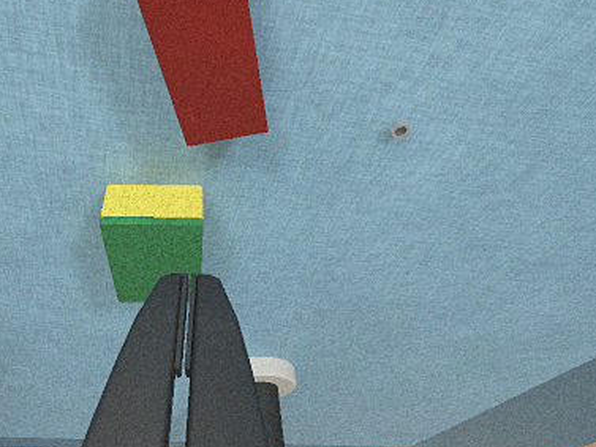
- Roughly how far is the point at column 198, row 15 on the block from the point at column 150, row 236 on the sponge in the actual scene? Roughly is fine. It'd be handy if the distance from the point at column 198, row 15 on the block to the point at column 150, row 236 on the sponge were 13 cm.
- 14 cm.
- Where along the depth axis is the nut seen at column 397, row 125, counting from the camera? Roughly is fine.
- 26 cm.
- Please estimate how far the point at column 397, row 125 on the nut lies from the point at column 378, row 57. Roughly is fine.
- 4 cm.
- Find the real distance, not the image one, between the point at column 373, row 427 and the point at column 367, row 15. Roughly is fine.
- 71 cm.
